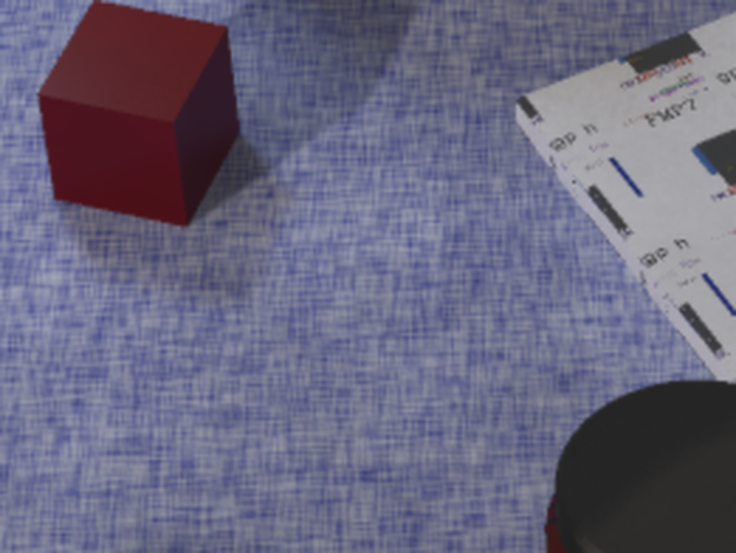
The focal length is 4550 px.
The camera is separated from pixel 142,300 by 1.48 metres.
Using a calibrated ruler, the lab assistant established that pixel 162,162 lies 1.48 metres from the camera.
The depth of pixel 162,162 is 1.48 metres.
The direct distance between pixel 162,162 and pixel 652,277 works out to 0.16 metres.
